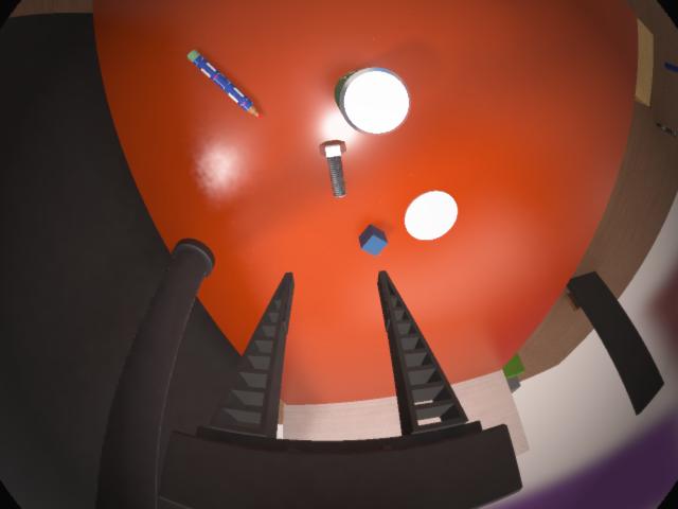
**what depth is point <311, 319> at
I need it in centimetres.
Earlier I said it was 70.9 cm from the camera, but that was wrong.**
58.5

